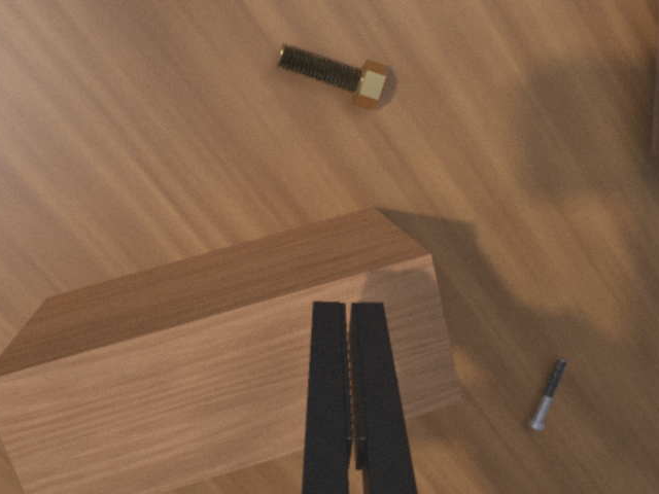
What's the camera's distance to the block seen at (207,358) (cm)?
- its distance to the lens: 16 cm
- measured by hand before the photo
16

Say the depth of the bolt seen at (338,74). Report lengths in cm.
20.3

